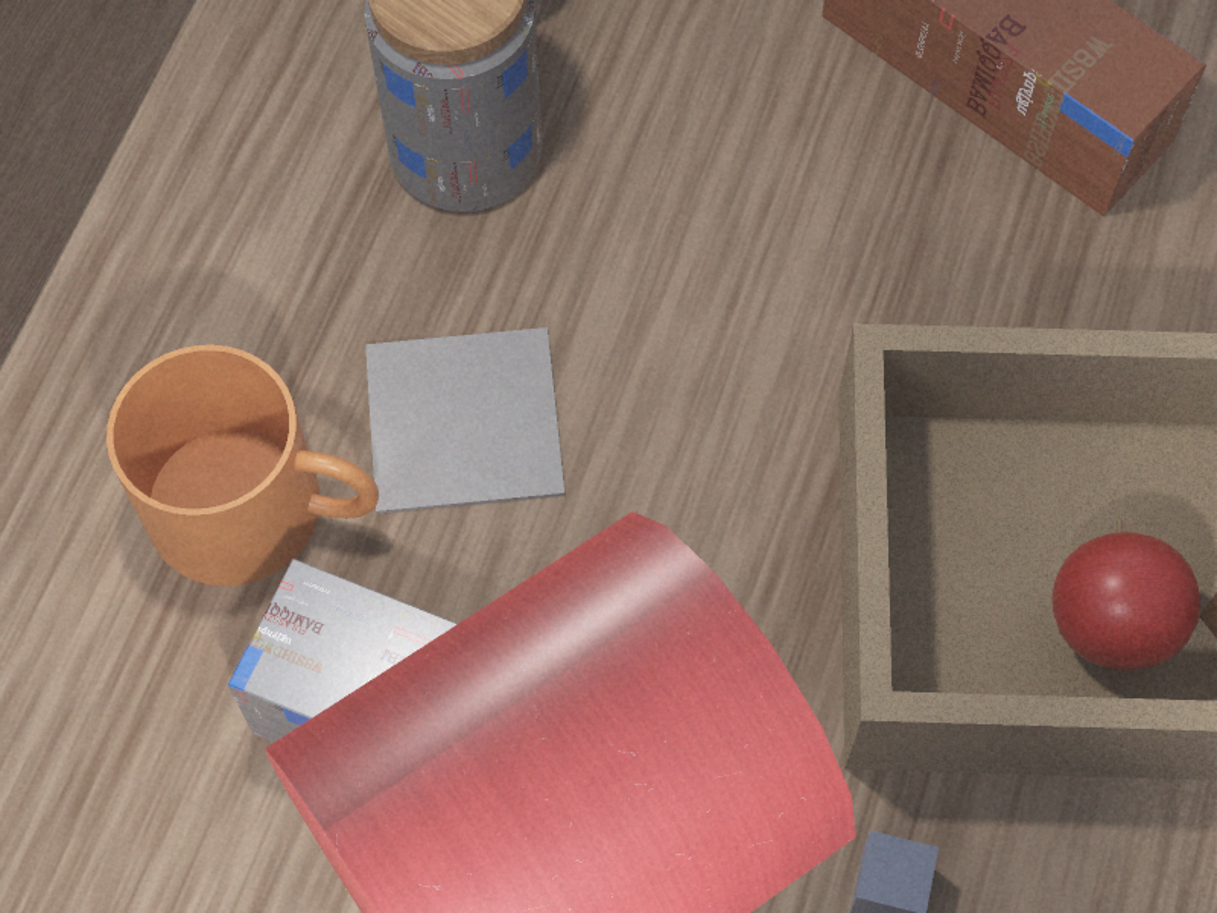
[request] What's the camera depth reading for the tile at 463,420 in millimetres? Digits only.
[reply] 1076
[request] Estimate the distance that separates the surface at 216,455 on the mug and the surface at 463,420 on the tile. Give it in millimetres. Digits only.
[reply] 126
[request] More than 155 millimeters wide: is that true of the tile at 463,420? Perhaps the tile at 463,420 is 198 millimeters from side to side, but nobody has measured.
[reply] Nope.
